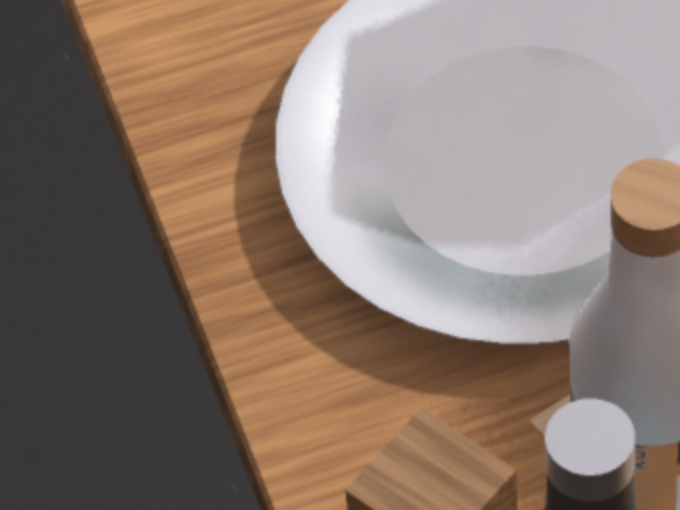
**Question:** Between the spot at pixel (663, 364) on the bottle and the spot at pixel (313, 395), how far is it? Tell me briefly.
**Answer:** roughly 0.23 m

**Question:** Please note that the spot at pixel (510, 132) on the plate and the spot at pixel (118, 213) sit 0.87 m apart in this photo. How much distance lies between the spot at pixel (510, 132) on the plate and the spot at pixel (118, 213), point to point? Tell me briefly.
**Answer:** 0.87 m

